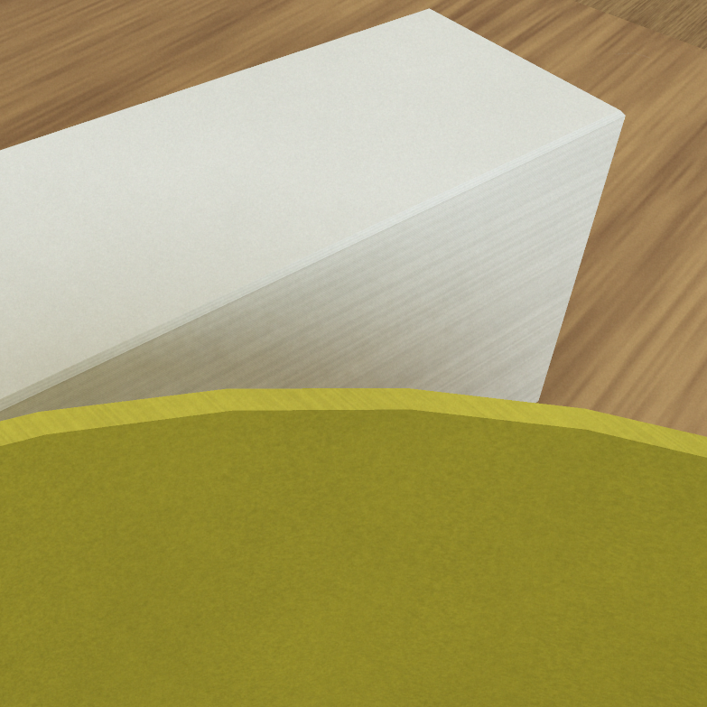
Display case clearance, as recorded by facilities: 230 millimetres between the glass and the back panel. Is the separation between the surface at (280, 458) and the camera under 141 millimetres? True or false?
true
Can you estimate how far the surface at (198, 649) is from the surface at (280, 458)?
Roughly 29 millimetres in a straight line.
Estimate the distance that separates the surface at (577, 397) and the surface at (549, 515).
roughly 180 millimetres
